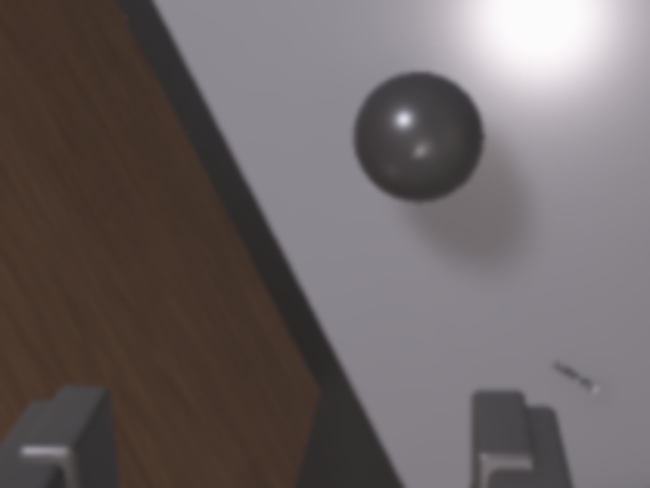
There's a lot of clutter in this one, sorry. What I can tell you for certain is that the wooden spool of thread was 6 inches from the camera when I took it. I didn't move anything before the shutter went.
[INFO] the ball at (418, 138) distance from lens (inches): 16
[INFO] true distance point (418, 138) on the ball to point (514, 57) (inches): 3
